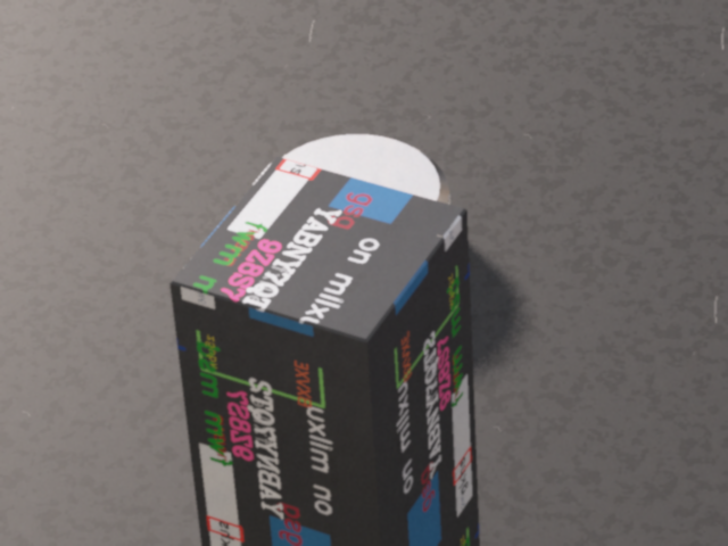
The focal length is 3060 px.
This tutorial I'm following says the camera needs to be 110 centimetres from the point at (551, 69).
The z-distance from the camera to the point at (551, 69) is 144.4 centimetres.
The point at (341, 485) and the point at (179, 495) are 20.5 centimetres apart.
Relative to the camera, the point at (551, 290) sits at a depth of 132.2 centimetres.
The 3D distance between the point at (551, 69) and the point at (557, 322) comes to 18.1 centimetres.
